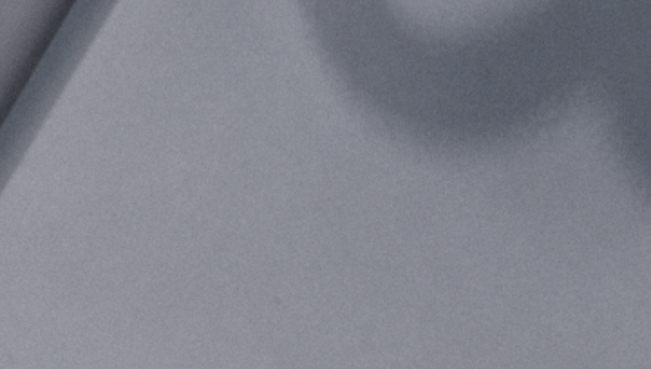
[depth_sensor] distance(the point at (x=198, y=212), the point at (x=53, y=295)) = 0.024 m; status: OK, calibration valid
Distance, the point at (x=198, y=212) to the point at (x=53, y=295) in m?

0.024 m

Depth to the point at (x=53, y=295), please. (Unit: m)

0.151 m

